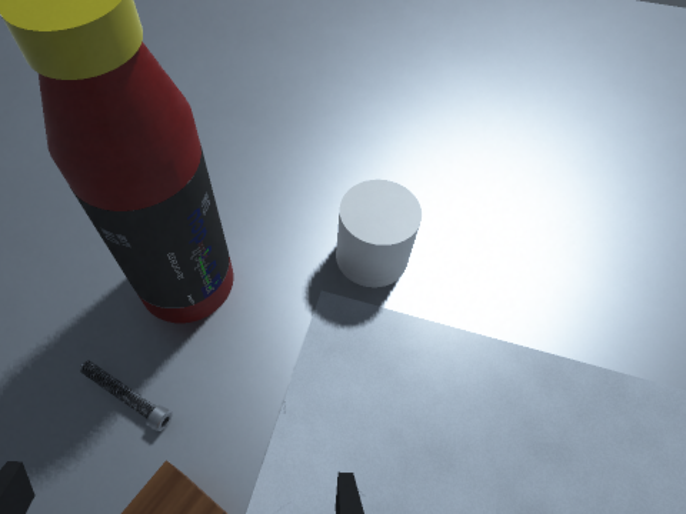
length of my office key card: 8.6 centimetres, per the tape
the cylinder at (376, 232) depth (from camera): 20.8 centimetres
